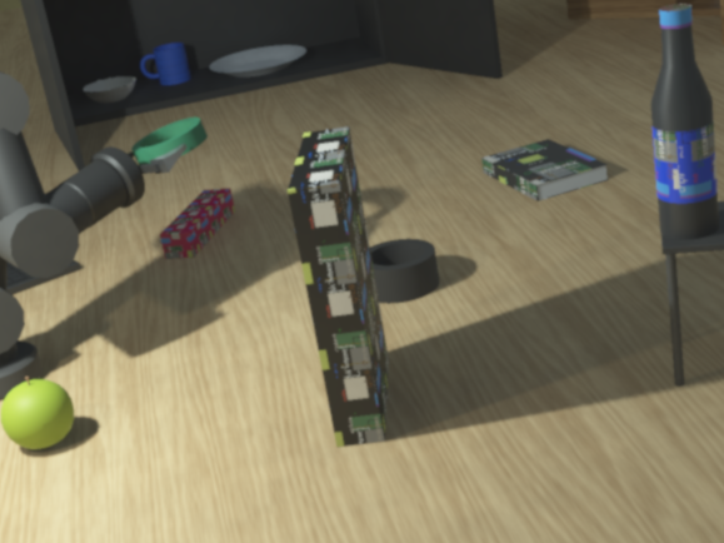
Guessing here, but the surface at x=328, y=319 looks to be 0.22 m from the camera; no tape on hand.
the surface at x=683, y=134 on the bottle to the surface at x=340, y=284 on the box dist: 0.37 m.
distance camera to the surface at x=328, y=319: 1.27 m.
